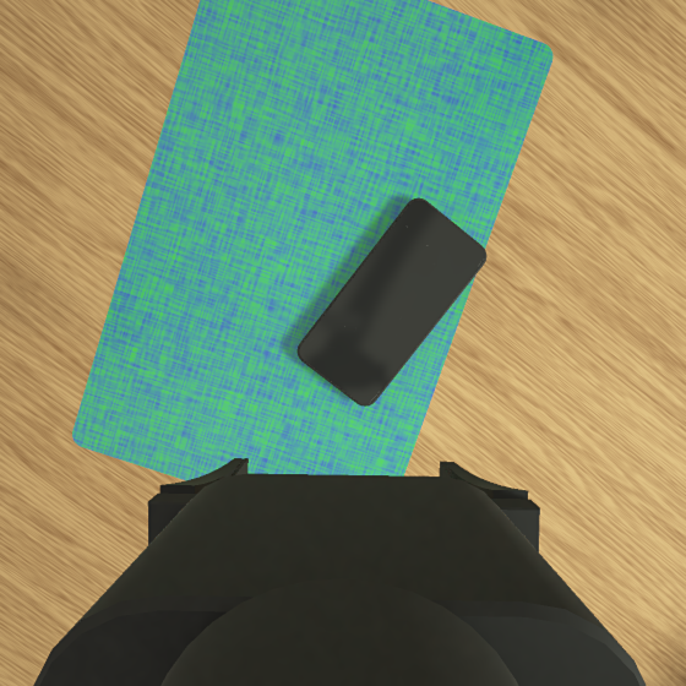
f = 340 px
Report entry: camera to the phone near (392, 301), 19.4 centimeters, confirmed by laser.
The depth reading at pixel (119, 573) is 21 centimeters.
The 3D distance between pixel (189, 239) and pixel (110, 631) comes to 19.5 centimeters.
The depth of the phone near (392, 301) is 19.4 centimeters.
